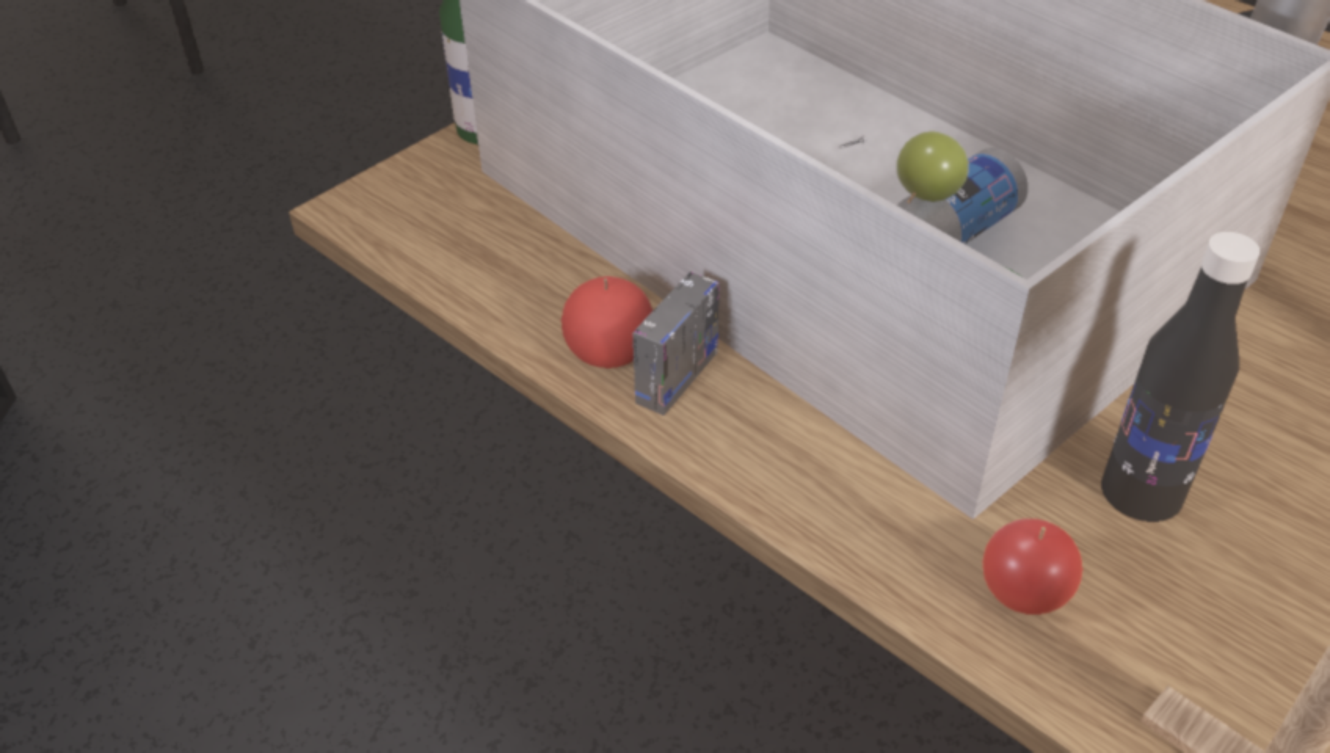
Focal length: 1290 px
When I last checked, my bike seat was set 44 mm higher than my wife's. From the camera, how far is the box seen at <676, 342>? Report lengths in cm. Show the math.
Physical size ≈ 10.1 cm
Endpoints: (635, 389), (718, 292)
Size in the image = √((718 − 635)² + (389 − 292)²) = 128 px
Distance from the camera = focal length × physical size ÷ size in the image = 1290 × 10.1 ÷ 128 = 101.8 cm
